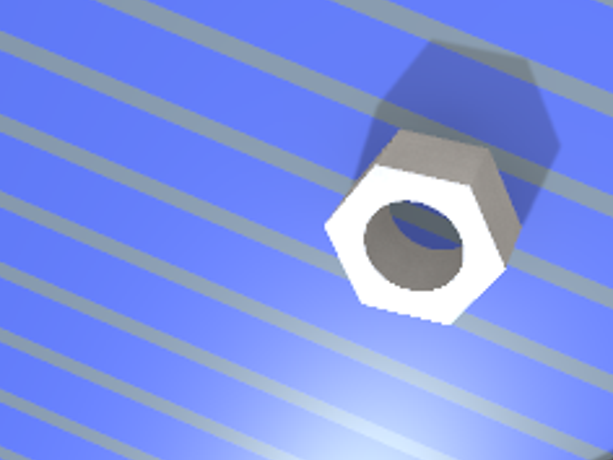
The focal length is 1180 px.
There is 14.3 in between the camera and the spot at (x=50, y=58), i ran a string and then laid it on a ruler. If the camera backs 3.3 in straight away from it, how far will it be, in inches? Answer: 17.6
